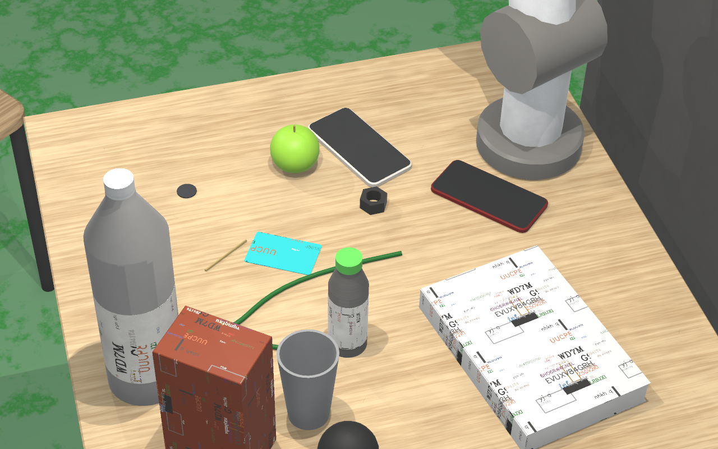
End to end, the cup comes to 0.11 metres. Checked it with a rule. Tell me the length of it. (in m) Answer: 0.11 metres.
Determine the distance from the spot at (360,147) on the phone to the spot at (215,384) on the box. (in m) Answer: 0.55 metres.
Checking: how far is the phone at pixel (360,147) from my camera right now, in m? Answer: 1.82 metres.
